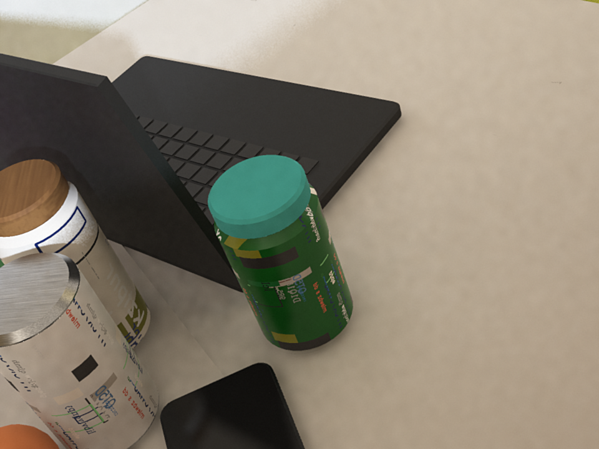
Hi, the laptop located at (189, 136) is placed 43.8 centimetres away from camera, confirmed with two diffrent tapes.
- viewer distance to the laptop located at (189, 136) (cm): 43.8
